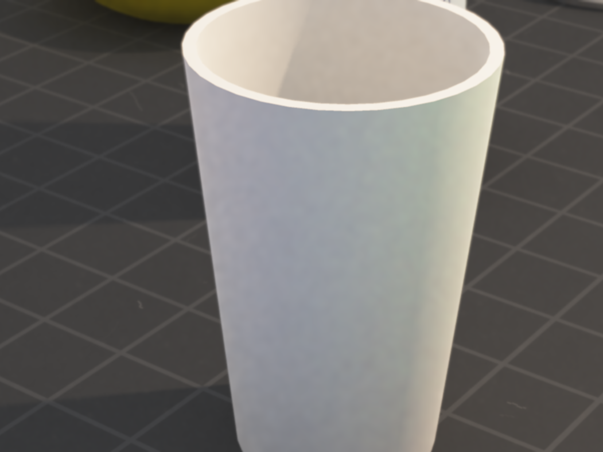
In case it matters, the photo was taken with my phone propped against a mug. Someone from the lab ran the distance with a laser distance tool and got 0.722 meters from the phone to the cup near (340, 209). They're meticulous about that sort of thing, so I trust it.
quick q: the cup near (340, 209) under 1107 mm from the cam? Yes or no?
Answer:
Yes
